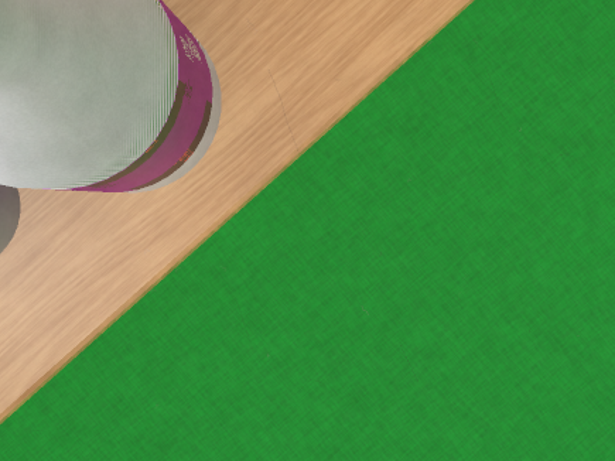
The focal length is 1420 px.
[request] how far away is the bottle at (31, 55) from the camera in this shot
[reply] 13.6 in
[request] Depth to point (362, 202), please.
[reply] 59.8 in
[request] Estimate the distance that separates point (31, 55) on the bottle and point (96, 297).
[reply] 10.2 in
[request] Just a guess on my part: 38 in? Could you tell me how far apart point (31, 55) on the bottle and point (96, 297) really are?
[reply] 10.2 in
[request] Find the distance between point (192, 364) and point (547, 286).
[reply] 15.3 in
